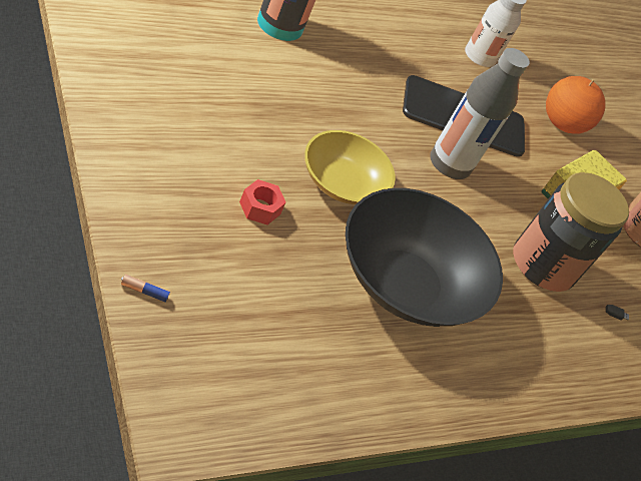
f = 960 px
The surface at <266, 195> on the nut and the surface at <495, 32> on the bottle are 17.1 in apart.
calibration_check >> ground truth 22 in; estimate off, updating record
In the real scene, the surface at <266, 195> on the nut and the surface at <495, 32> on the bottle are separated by 22 in, point to point.
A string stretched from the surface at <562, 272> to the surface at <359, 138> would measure 13.3 in.
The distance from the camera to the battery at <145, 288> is 43.9 in.
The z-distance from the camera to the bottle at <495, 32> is 62.6 in.
